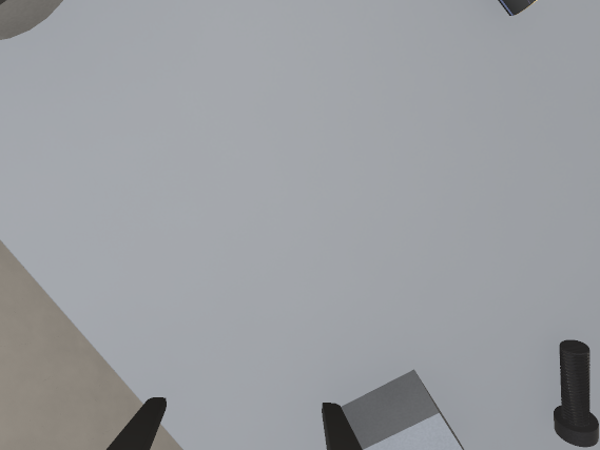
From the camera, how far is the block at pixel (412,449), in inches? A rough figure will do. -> 5 inches.
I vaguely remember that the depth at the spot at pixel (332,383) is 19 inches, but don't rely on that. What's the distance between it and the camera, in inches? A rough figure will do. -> 5 inches.
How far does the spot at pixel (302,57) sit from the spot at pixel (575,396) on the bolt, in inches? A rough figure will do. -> 6 inches.
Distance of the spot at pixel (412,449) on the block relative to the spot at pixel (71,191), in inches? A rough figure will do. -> 5 inches.
